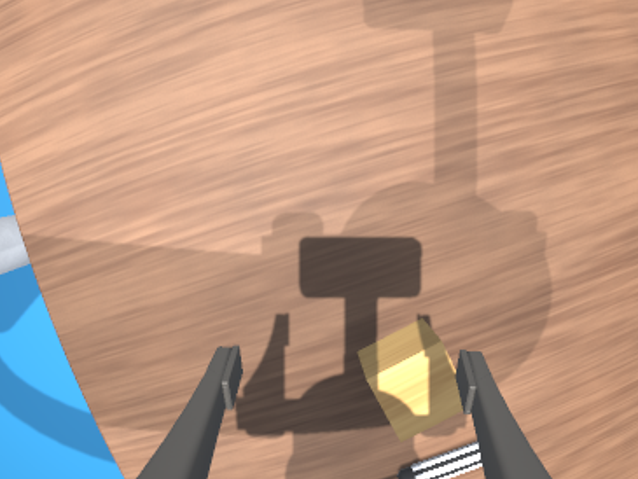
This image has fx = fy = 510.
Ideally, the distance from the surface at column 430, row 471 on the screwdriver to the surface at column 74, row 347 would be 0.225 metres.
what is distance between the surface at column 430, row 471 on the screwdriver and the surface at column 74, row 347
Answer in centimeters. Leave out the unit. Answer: 21.8
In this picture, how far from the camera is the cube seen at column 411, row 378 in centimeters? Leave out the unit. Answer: 23.5
